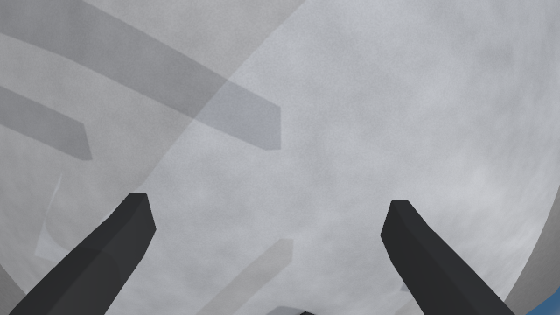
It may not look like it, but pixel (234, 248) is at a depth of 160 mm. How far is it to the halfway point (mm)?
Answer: 80 mm.
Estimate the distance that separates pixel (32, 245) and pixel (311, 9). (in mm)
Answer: 252 mm.
